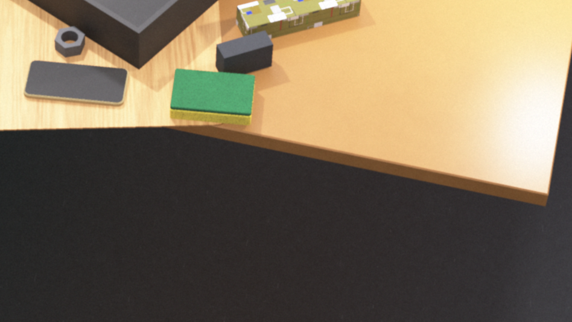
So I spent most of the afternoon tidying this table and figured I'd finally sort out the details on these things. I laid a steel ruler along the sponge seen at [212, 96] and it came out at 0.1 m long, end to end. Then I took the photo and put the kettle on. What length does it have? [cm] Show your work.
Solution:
Actual span ≈ 10.0 cm (your figure)
Answer: 10.0 cm
